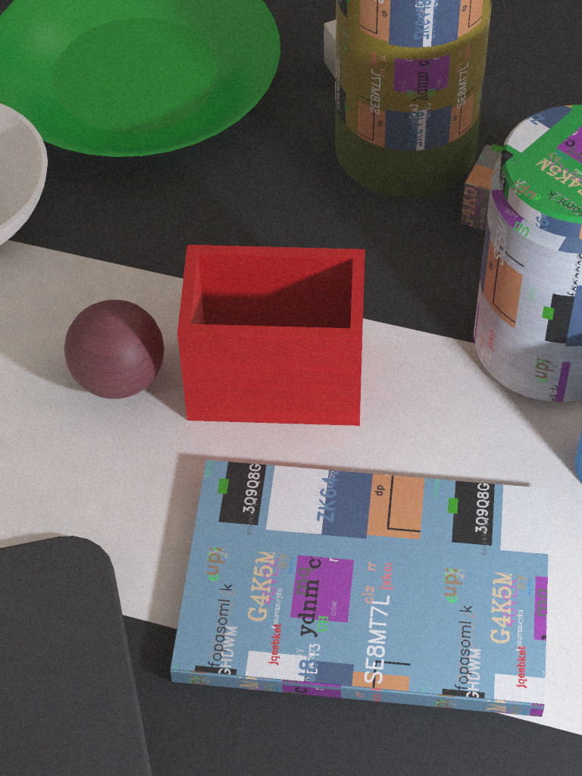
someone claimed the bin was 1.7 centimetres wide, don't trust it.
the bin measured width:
9.4 centimetres
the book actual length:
18.1 centimetres
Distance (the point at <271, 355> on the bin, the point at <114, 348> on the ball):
8.6 centimetres
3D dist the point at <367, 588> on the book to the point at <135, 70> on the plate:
41.3 centimetres
